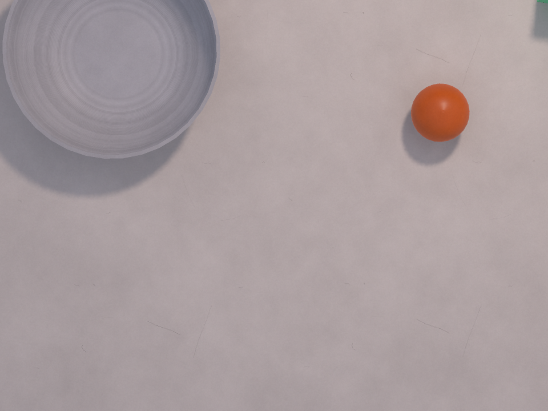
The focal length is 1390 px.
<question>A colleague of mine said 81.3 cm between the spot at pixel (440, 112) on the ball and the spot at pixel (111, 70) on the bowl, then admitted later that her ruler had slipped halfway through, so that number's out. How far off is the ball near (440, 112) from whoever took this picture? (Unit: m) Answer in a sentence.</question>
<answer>The range from the camera to the ball near (440, 112) is 1.082 meters.</answer>
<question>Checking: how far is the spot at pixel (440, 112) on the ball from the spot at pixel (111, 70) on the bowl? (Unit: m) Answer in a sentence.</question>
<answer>Between the spot at pixel (440, 112) on the ball and the spot at pixel (111, 70) on the bowl, the distance is 0.269 meters.</answer>
